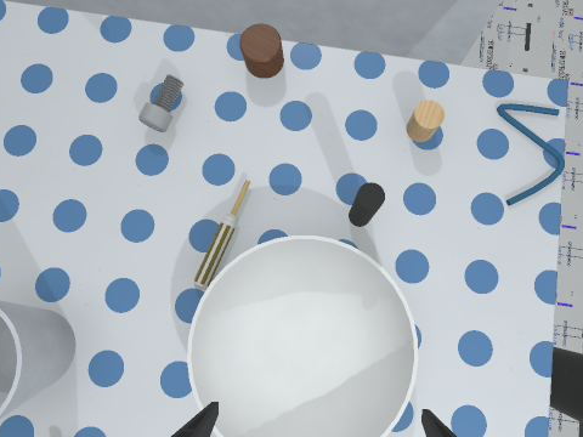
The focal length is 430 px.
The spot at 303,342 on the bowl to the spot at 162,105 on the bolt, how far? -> Around 9.2 inches
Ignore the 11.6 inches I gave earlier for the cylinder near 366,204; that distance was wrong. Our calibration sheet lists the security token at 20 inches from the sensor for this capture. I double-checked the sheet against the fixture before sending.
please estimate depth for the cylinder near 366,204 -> Around 11.3 inches
